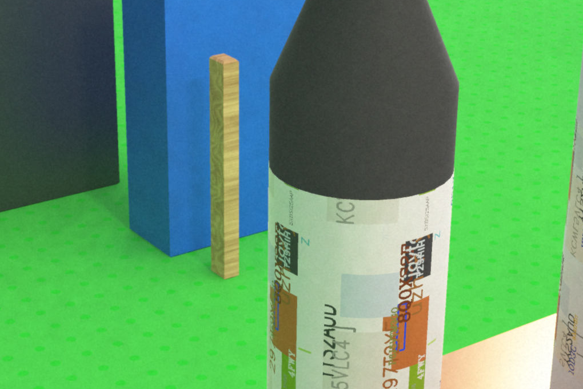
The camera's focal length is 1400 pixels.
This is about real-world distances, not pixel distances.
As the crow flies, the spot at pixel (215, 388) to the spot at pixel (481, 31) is 2.03m.
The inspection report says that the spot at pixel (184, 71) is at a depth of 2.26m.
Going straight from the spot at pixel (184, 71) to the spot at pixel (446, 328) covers 0.59m.
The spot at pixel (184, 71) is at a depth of 2.26m.
